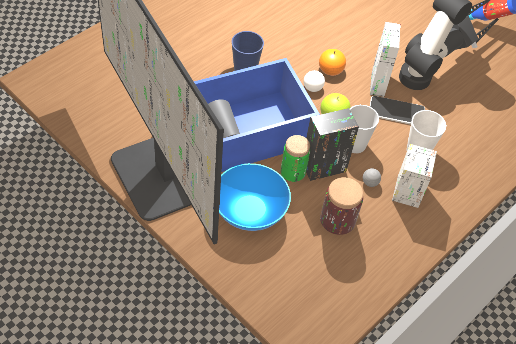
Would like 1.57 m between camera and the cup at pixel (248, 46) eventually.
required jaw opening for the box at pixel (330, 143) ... 0.11 m.
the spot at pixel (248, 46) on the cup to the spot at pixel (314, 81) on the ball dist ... 0.2 m.
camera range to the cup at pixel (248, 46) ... 2.06 m.
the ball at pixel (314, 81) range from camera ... 2.02 m.
